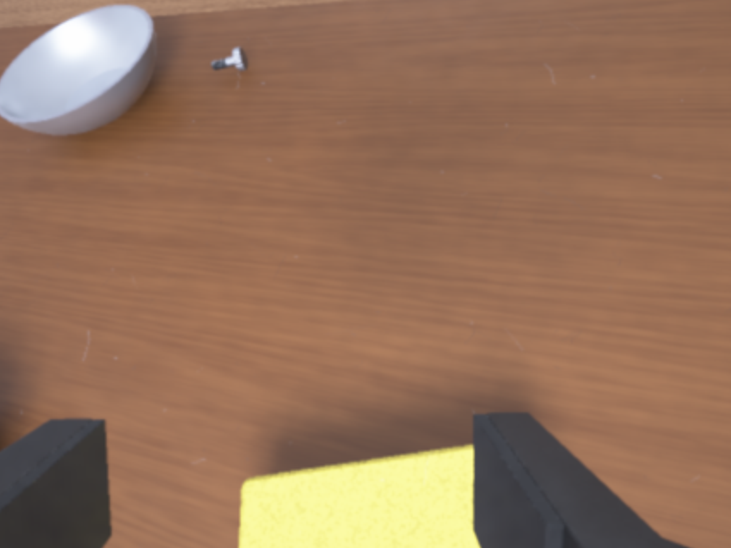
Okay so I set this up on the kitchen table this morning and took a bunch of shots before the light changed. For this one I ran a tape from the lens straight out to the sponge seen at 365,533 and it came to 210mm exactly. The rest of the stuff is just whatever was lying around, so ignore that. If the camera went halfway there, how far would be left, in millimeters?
105mm.
